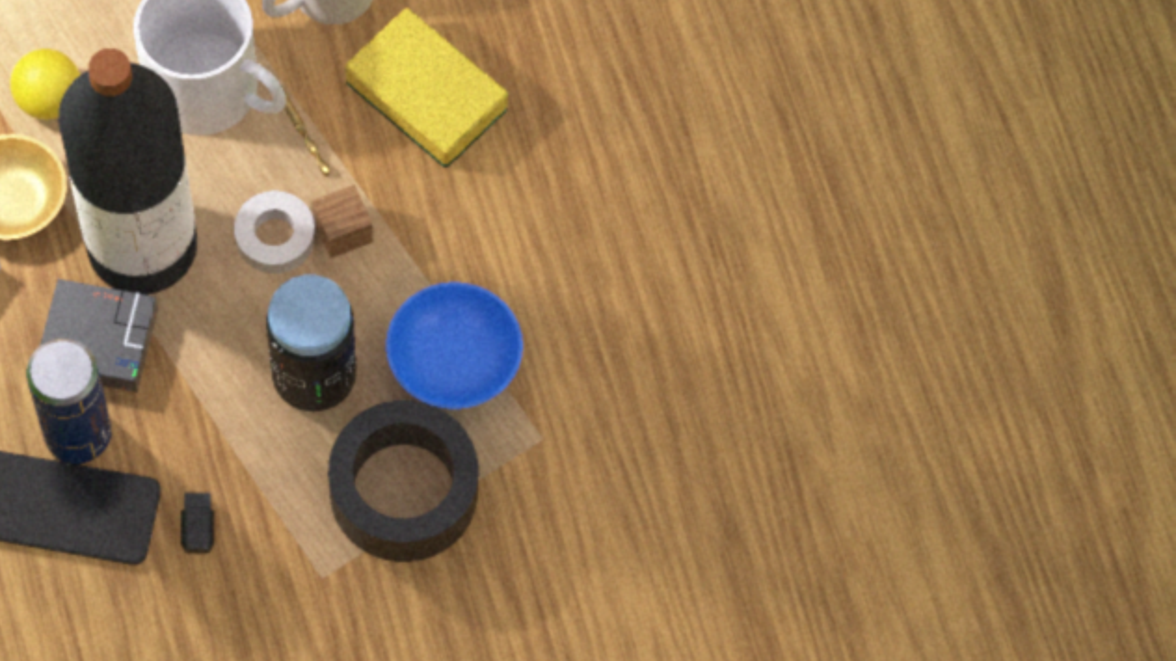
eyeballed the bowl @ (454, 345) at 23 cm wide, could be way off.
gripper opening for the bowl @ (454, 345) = 10 cm.
